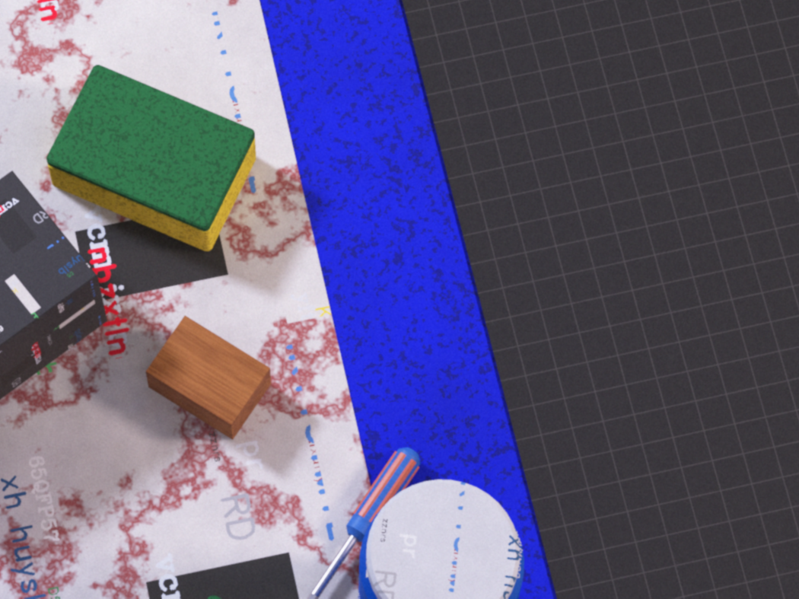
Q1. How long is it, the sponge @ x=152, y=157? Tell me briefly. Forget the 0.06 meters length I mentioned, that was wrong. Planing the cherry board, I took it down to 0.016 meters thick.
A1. Looks like 0.1 meters.

